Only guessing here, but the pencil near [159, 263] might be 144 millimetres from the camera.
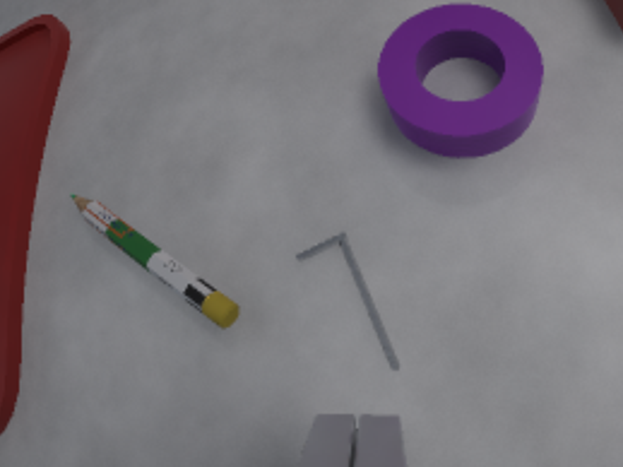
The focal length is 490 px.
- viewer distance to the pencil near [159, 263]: 193 millimetres
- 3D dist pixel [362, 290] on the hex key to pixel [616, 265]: 91 millimetres
